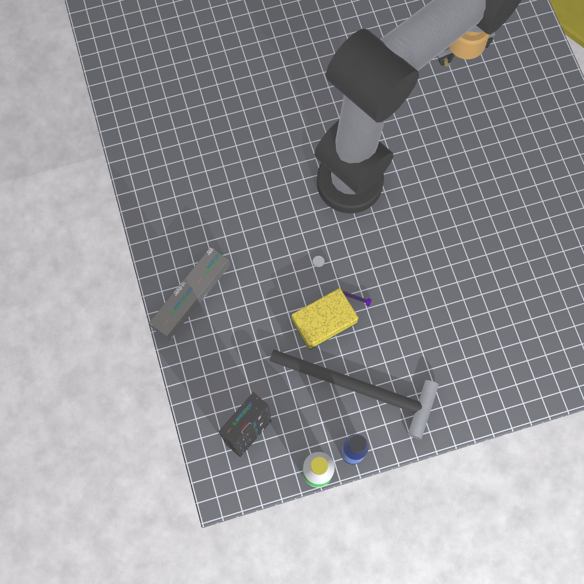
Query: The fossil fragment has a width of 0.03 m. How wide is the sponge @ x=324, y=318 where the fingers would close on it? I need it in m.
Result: 0.08
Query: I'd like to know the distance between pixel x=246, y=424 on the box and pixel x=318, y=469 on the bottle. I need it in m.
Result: 0.15
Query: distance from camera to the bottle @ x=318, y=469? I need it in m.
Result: 1.5
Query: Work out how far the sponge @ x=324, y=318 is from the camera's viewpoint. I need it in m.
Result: 1.66
